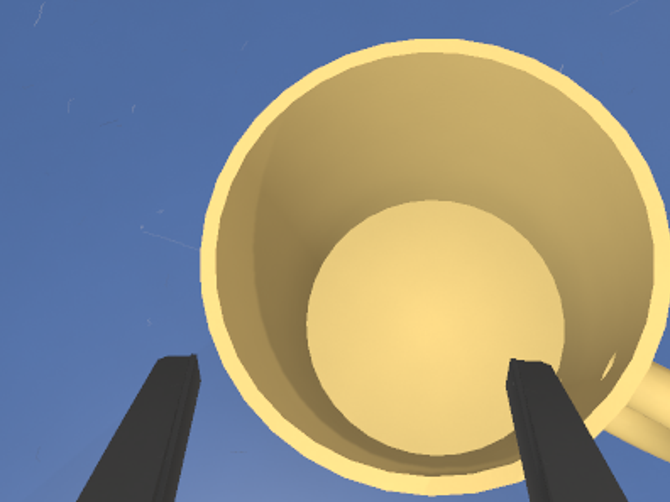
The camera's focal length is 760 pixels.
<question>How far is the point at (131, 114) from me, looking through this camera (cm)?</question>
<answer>Relative to the camera, the point at (131, 114) sits at a depth of 27 centimetres.</answer>
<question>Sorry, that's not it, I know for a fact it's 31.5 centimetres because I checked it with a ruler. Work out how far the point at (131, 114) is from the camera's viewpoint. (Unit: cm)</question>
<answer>The range from the camera to the point at (131, 114) is 31.5 centimetres.</answer>
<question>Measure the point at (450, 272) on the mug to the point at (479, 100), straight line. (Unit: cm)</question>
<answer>Going straight from the point at (450, 272) on the mug to the point at (479, 100) covers 9.8 centimetres.</answer>
